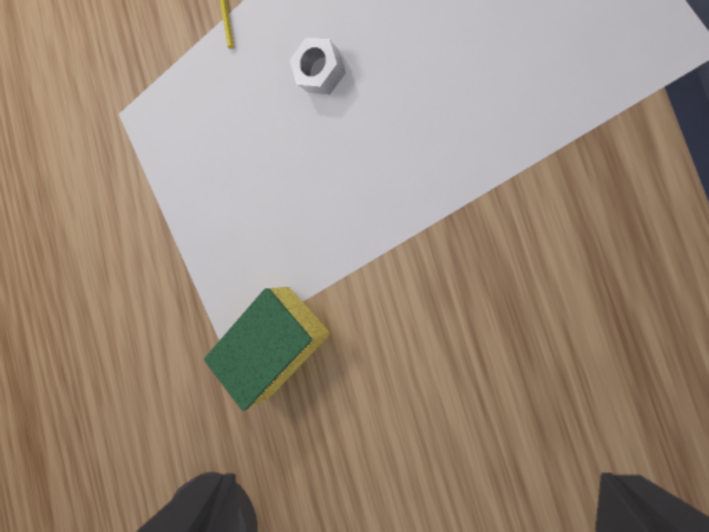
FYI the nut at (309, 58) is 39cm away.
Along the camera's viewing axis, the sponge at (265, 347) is 37.1cm out.
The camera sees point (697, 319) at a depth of 29.8cm.
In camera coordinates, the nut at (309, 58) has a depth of 39cm.
